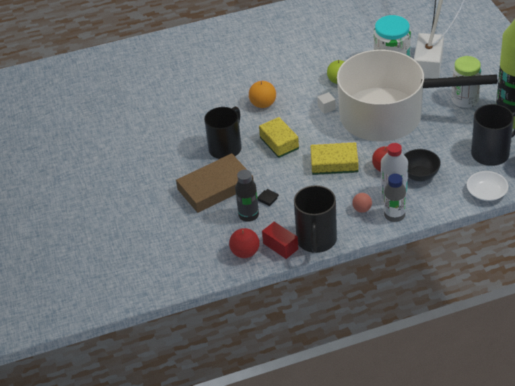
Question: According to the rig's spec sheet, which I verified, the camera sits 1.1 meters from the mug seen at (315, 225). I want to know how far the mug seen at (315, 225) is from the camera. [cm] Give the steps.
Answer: Depth ≈ 110.0 cm (your figure)
No estimate is needed, so the answer is 110.0 cm.
